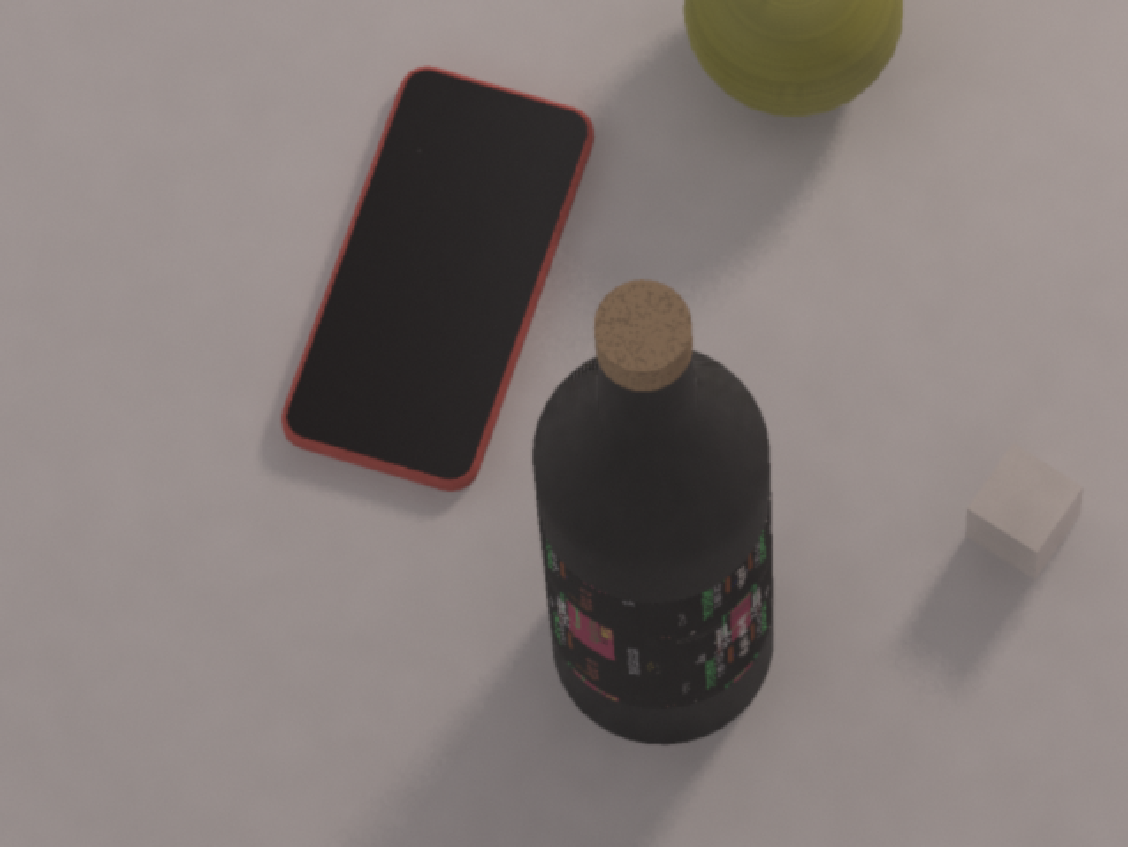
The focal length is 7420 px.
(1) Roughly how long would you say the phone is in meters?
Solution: 0.15 m
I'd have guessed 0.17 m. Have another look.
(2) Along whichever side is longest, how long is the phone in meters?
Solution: 0.15 m
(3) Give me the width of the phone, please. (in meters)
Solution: 0.07 m
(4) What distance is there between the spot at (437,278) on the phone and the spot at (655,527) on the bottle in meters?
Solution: 0.26 m
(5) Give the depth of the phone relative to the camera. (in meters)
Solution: 2.58 m
